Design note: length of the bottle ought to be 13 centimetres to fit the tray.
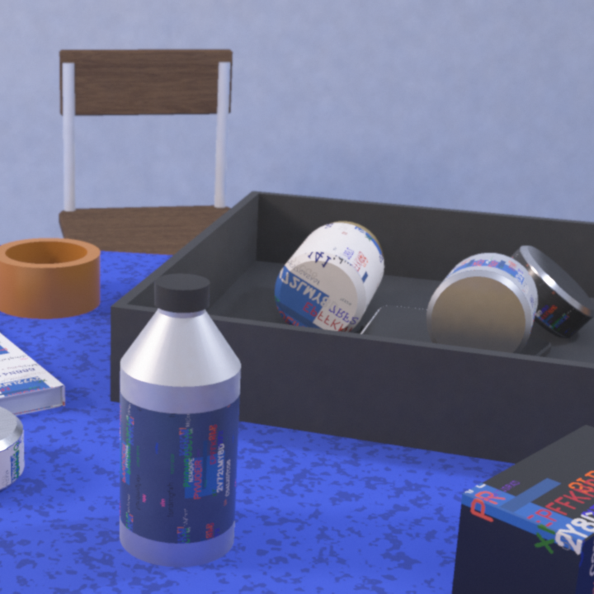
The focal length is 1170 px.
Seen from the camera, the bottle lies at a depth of 63.2 centimetres.
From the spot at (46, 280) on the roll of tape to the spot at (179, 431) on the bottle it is 43.1 centimetres.
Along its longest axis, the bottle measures 16.4 centimetres.
